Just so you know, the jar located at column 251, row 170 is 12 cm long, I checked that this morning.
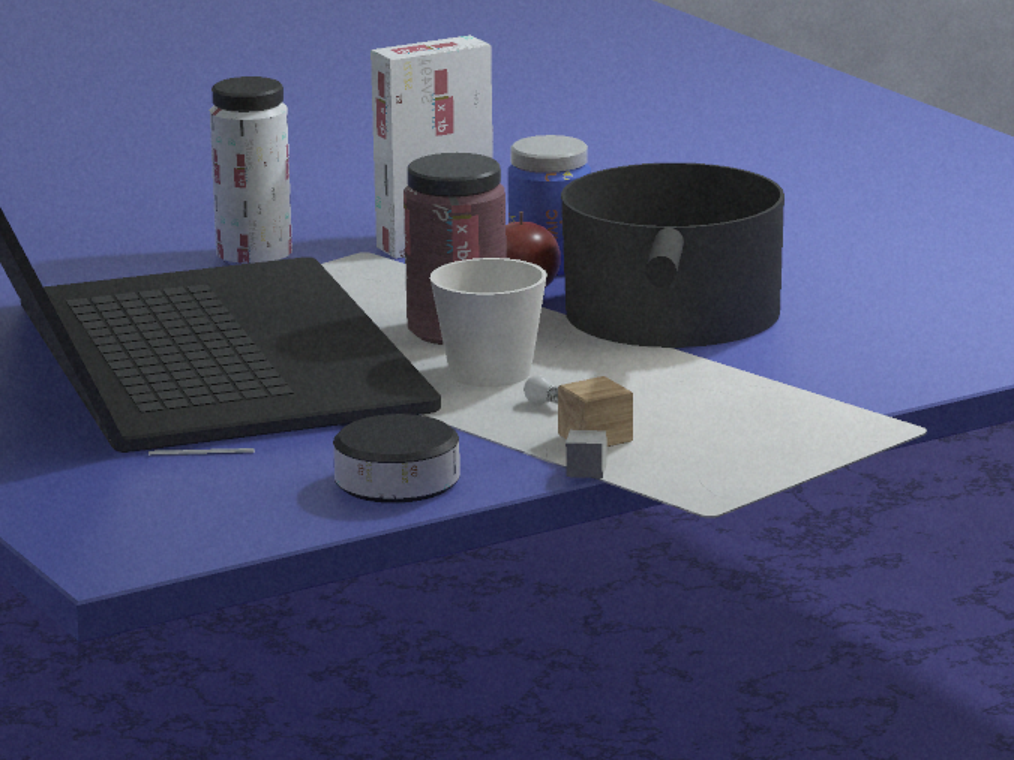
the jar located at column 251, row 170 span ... 12 cm
